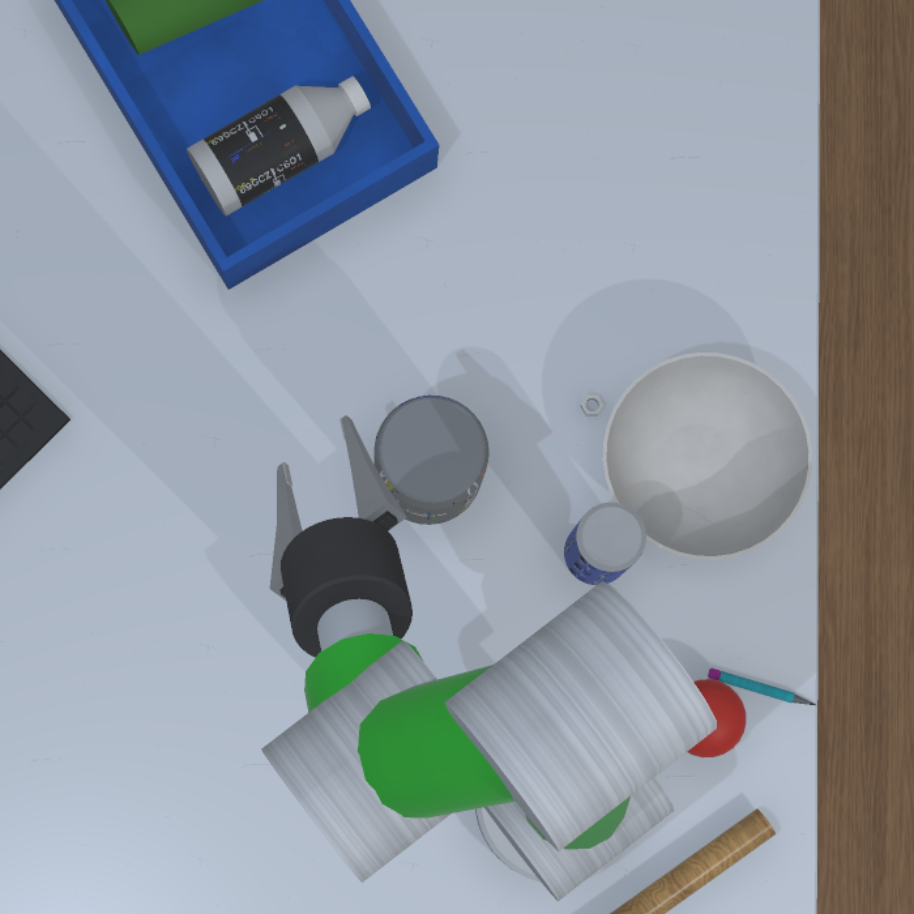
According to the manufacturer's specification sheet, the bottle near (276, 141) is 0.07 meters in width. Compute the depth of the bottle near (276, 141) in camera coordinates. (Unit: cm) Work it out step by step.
True size = 7.0 cm (your figure)
Edges: (264, 103), (302, 170)
Size in the image = √((302 − 264)² + (170 − 103)²) = 77 px
Focal length ≈ 2540 px
Depth = focal length × true size ÷ size in the image = 2540 × 7.0 ÷ 77 = 230.9 cm
